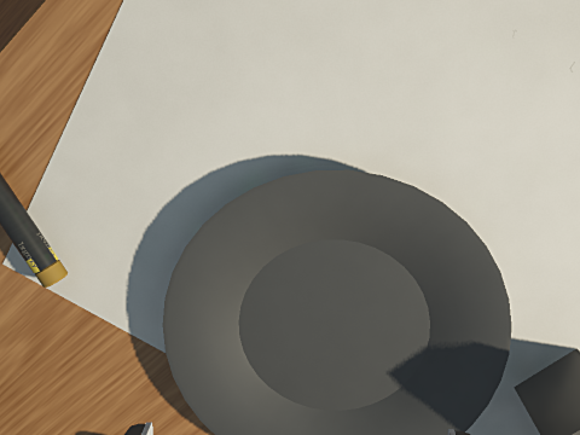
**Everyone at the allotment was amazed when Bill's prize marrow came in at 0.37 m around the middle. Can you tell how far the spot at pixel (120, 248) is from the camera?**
About 0.33 m

